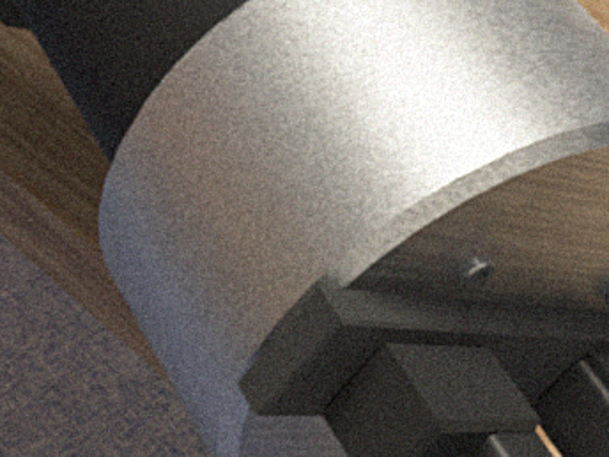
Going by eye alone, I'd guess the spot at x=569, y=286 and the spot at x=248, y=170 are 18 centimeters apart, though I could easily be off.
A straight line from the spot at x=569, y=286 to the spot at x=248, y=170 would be 5 centimeters long.
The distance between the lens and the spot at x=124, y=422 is 139 centimeters.
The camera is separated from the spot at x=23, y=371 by 142 centimeters.
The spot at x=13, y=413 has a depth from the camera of 138 centimeters.
